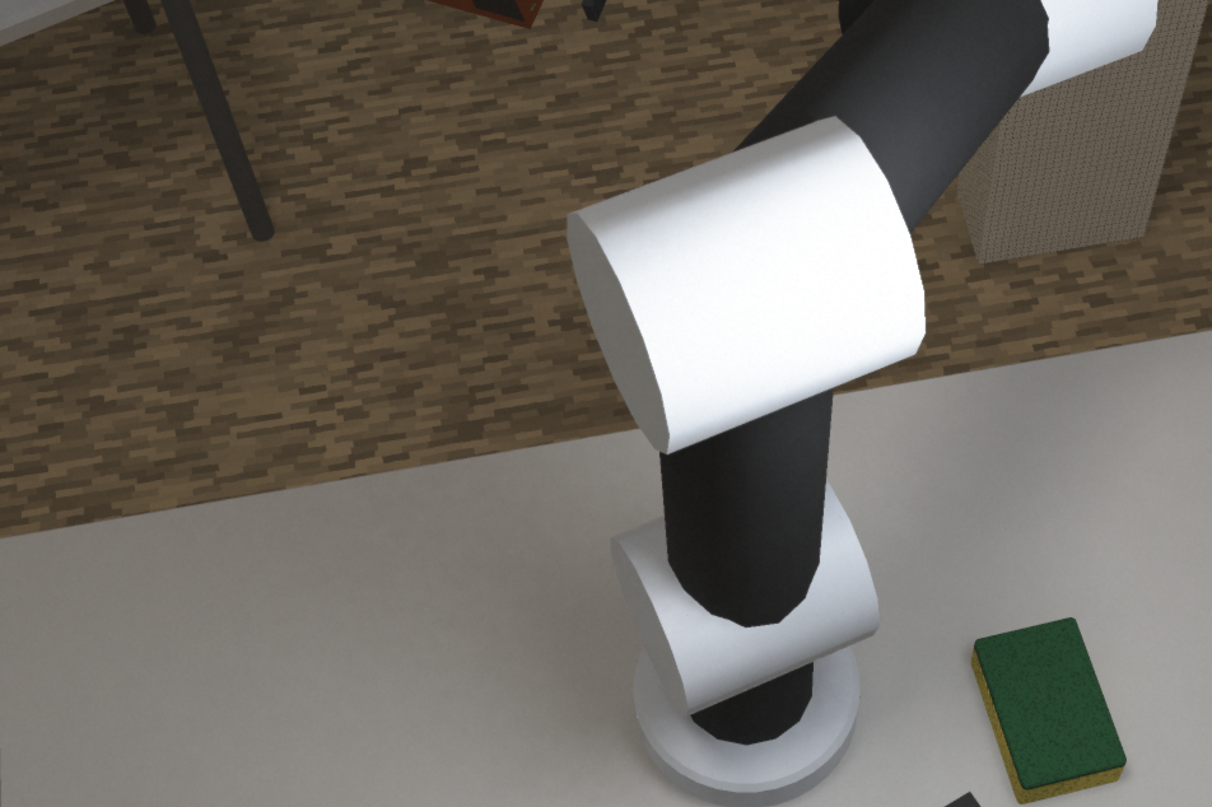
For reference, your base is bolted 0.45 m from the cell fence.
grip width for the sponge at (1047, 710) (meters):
0.07
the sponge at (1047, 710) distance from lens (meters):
1.175
